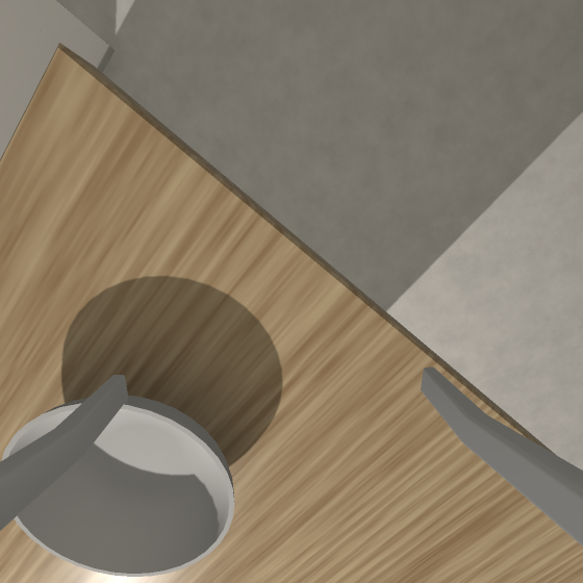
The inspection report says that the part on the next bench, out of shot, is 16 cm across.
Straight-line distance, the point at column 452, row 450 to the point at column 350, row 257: 60 cm.
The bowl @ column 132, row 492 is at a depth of 21 cm.
